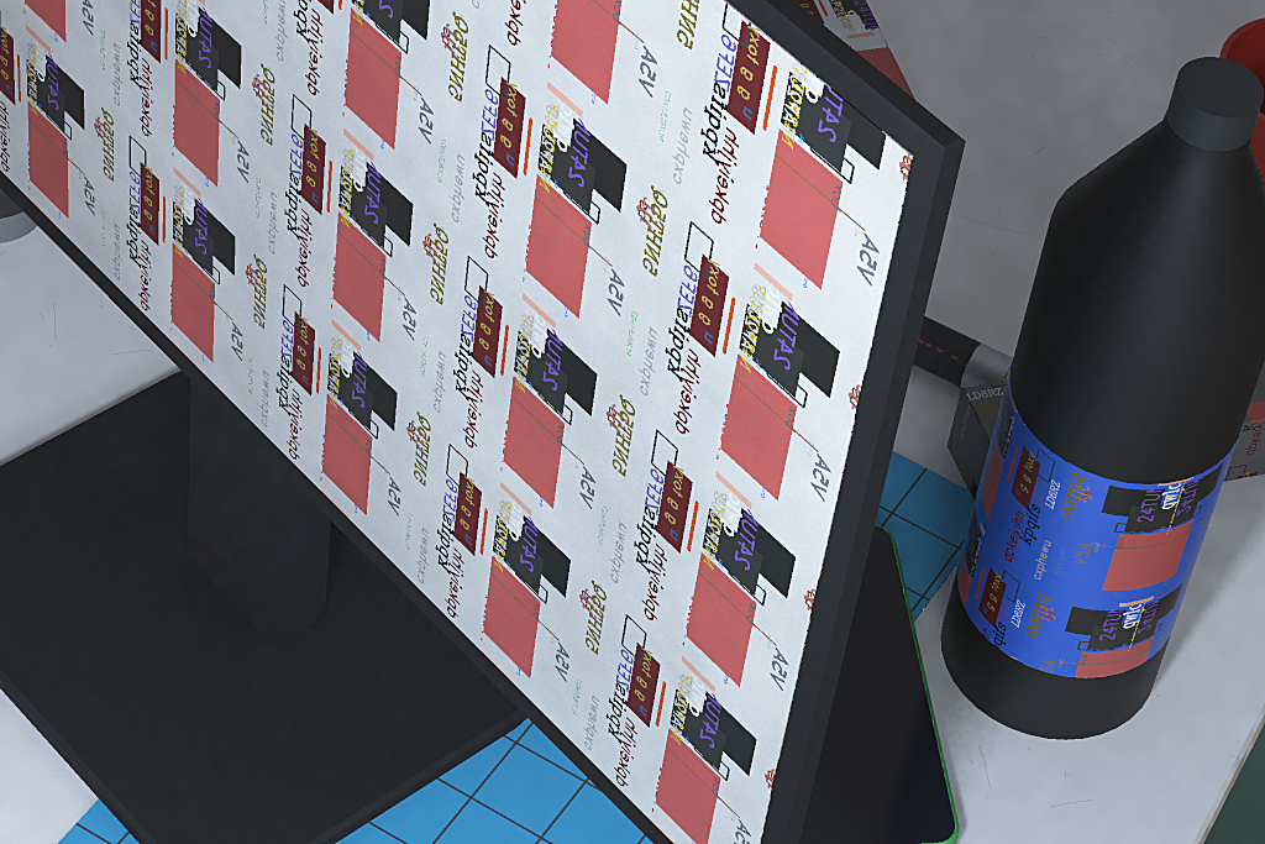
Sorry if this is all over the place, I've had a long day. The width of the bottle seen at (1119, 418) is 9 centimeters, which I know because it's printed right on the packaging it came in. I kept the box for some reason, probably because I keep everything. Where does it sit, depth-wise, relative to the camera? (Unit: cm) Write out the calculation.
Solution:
Actual size ≈ 9.0 cm (from the question)
Endpoints: (1014, 359), (1240, 434)
Apparent size = √((1240 − 1014)² + (434 − 359)²) = 238 px
Focal length ≈ 3530 px
Depth = focal length × actual size / apparent size = 3530 × 9.0 / 238 = 133.5 cm
